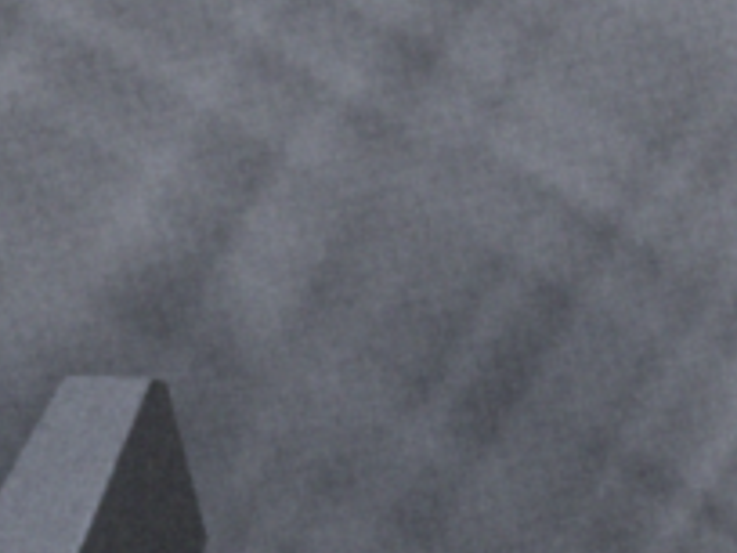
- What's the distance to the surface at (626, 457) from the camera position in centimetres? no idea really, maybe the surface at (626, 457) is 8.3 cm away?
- The camera is 11.6 cm from the surface at (626, 457).
